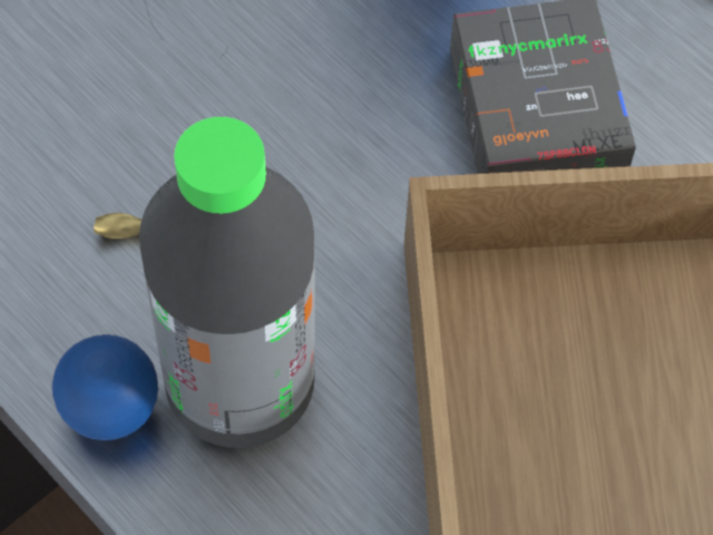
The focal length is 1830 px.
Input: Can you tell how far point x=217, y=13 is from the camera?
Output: Measured from the camera, point x=217, y=13 is 855 millimetres away.
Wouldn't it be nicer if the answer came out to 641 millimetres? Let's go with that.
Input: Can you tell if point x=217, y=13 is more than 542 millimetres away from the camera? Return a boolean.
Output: True
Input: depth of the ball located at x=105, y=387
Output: Along the camera's viewing axis, the ball located at x=105, y=387 is 720 millimetres out.
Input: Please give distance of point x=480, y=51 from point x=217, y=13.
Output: The vector from point x=480, y=51 to point x=217, y=13 has a length of 129 millimetres.
